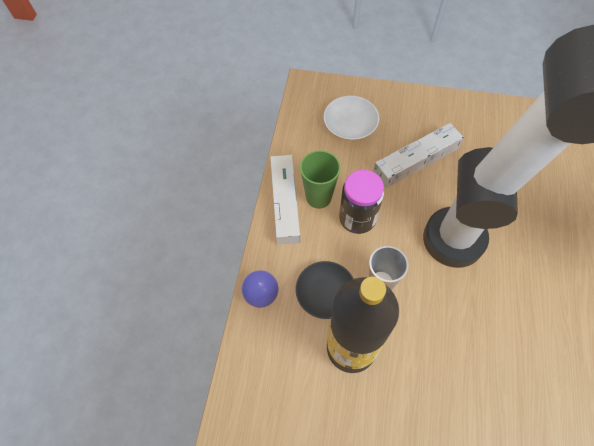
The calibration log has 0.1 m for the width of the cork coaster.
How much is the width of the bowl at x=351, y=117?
The bowl at x=351, y=117: about 0.121 m.
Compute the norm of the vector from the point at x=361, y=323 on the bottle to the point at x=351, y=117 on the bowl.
Around 0.596 m.
